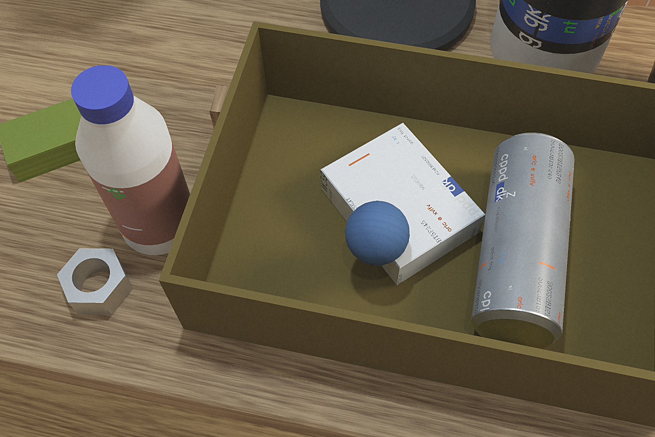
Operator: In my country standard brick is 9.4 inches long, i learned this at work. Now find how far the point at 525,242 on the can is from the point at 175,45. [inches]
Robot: 12.9 inches
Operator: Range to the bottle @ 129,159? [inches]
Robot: 16.2 inches
